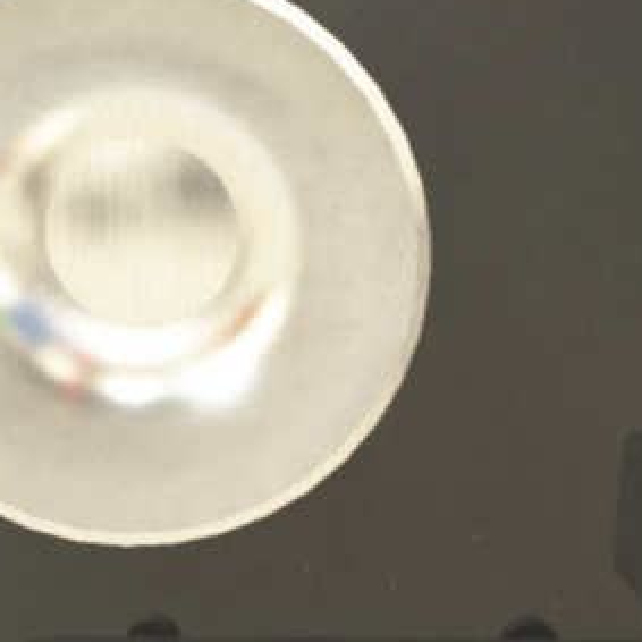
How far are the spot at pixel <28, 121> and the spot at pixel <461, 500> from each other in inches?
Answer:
6.8
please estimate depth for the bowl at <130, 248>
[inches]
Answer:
9.9
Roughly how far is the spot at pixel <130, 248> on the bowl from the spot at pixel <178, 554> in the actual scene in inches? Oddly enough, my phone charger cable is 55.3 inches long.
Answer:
3.9
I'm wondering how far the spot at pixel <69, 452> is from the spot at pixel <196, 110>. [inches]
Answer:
3.9
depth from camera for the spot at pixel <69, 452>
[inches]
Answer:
9.4
